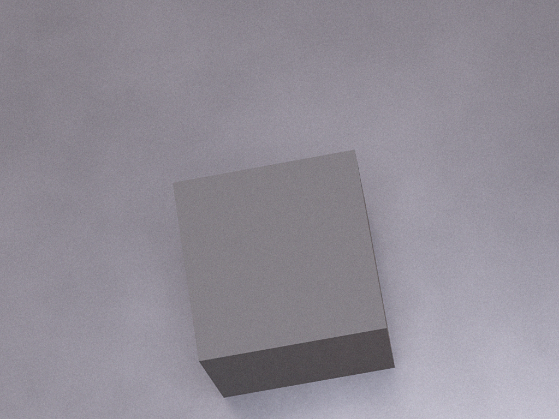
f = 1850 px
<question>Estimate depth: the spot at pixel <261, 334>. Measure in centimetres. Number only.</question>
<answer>59.2</answer>
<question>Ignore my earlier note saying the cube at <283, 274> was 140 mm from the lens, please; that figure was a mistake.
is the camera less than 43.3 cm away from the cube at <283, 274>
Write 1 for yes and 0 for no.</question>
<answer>0</answer>
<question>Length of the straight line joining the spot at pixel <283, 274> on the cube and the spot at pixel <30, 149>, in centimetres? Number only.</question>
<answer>13.5</answer>
